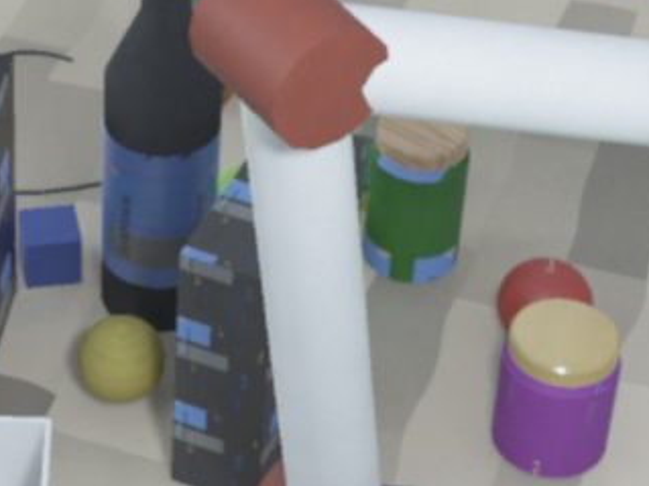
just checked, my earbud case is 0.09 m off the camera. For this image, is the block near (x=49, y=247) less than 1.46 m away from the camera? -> No
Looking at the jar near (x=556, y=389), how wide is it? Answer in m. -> Approximately 0.07 m
